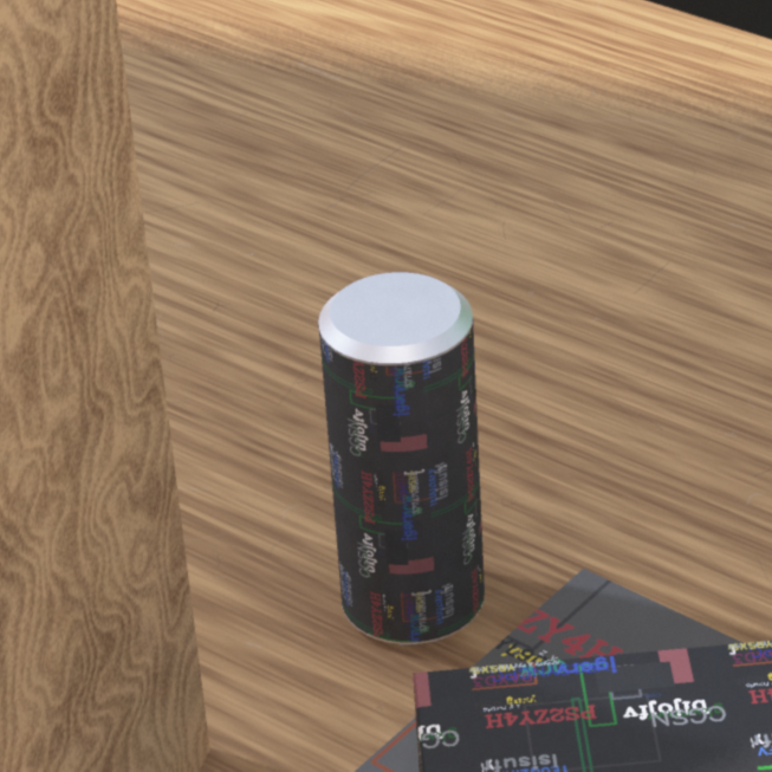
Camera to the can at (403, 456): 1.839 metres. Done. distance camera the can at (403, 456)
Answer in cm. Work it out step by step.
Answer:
Distance from the camera ≈ 183.9 cm, as given
Answer: 183.9 cm
